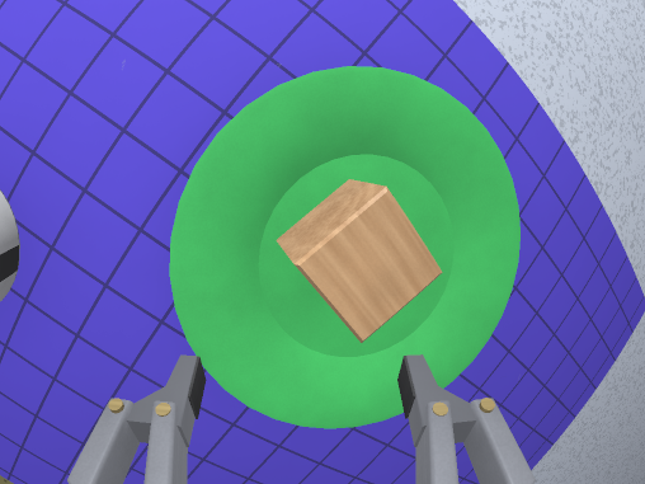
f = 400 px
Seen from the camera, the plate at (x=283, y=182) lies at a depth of 172 mm.
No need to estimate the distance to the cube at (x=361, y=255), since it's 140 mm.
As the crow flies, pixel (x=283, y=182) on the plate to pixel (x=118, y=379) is 126 mm.
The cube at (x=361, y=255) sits 140 mm from the camera.
